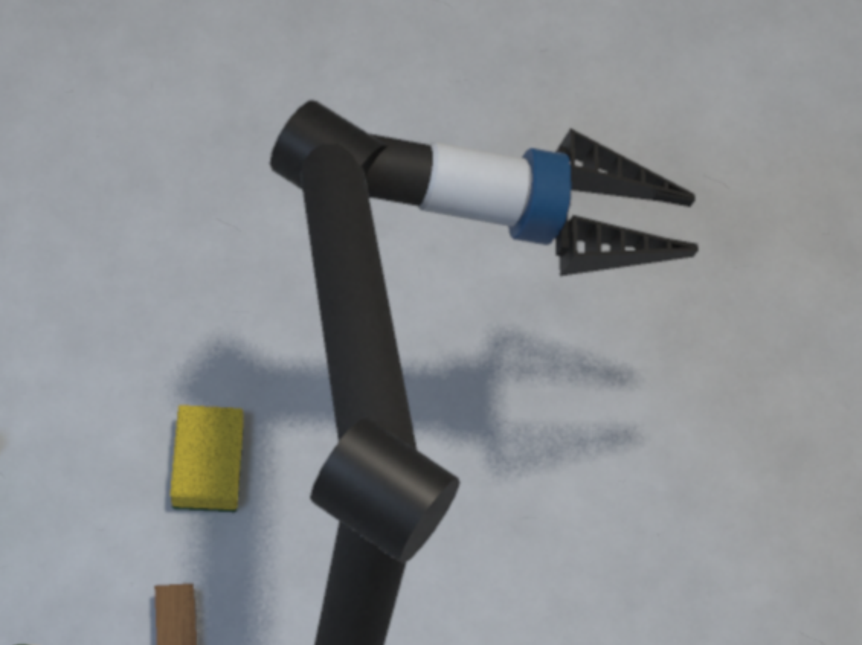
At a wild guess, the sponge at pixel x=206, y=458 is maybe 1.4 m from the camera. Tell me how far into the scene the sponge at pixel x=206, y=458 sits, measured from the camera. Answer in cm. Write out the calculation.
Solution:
Physical size ~ 9.1 cm
Endpoints: (203, 510), (210, 406)
Apparent size = sqrt((210 - 203)**2 + (510 - 406)**2) = 104 px
Focal length ~ 2070 px
Depth = focal length * physical size / apparent size = 2070 * 9.1 / 104 = 181.1 cm
